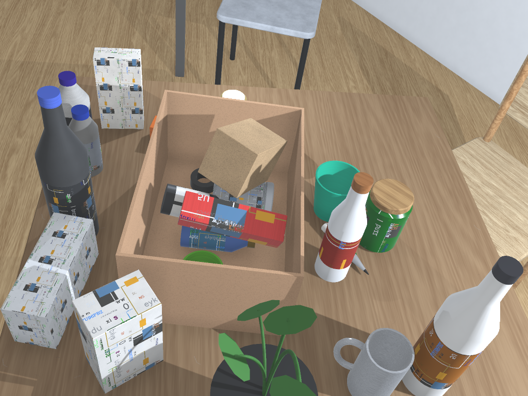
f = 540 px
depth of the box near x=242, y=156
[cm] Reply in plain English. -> Measured from the camera, the box near x=242, y=156 is 86.6 centimetres away.
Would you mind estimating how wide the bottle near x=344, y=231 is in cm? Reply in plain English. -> The width across the bottle near x=344, y=231 works out to 5.6 centimetres.
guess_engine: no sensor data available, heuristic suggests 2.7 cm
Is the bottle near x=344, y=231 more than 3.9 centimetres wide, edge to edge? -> yes
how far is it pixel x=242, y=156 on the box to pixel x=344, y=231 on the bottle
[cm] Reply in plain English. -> The Euclidean distance from pixel x=242, y=156 on the box to pixel x=344, y=231 on the bottle measures 20.3 centimetres.
